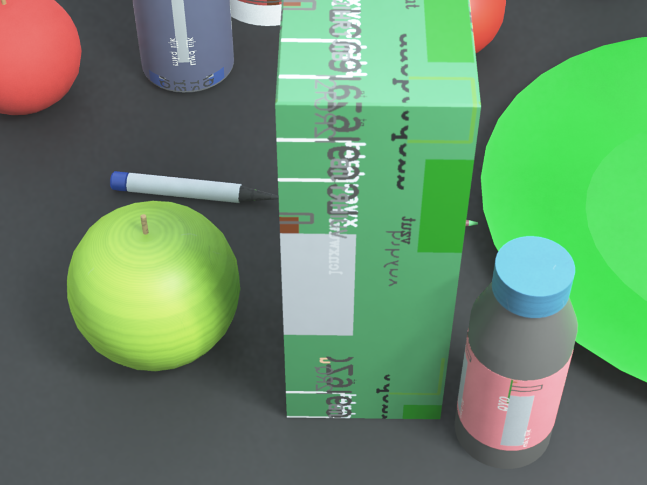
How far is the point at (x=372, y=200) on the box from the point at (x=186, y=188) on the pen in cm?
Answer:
21
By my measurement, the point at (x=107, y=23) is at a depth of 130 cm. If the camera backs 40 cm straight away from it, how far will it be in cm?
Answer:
170
